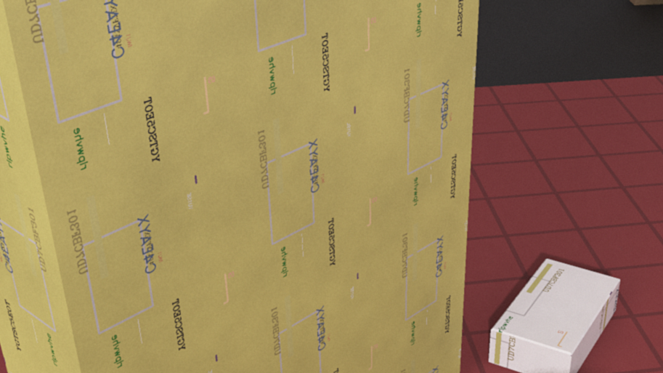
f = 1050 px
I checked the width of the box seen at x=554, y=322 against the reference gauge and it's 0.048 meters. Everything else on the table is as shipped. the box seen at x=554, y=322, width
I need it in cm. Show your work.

Actual size ≈ 4.8 cm, as given
Answer: 4.8 cm
